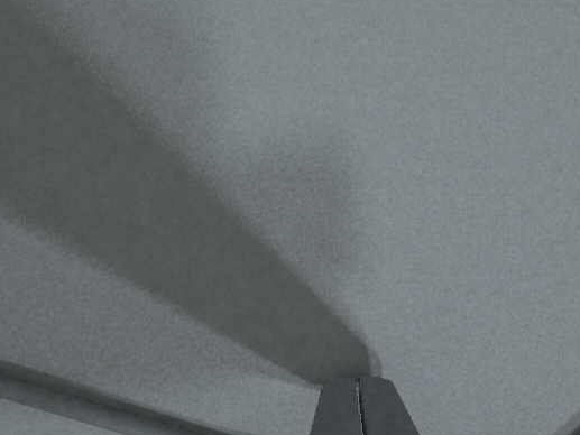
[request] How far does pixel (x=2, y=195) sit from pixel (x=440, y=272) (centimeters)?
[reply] 8.4 centimetres.
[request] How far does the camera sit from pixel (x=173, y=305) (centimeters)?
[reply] 11.3 centimetres.
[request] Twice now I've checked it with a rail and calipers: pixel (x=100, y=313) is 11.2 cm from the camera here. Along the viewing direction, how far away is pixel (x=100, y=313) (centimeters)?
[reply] 11.2 centimetres.
